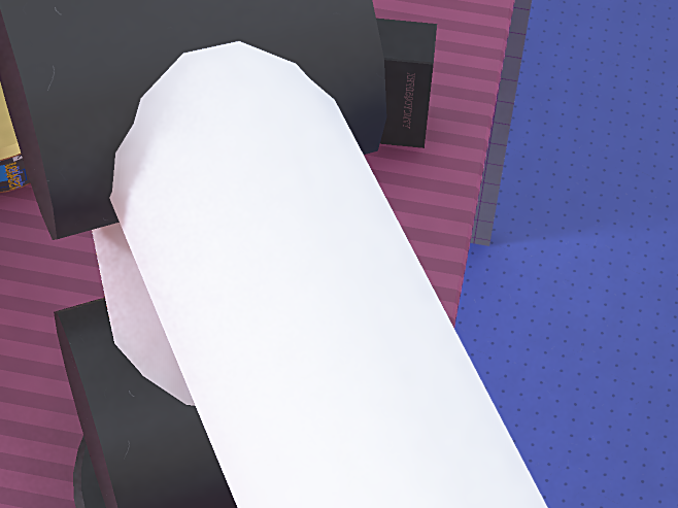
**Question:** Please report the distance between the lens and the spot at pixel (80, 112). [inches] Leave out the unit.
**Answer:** 19

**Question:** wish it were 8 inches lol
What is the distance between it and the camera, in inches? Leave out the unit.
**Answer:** 19

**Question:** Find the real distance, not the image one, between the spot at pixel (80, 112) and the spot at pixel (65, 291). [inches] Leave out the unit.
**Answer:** 13

